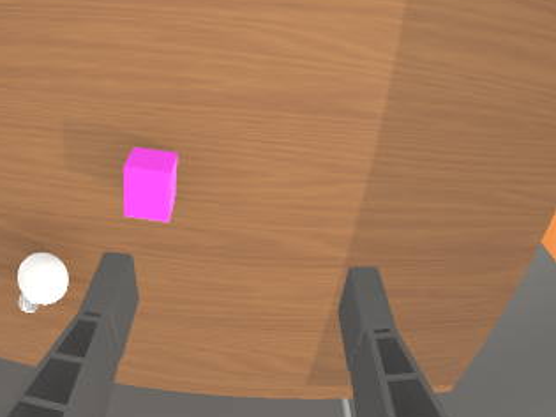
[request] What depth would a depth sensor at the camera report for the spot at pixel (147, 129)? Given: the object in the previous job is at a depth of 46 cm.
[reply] 20.1 cm
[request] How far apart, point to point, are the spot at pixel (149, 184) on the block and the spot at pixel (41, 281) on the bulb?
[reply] 9.6 cm
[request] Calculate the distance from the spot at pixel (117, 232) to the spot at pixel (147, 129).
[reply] 6.8 cm
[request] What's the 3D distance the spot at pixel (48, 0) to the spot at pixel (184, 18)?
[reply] 6.5 cm
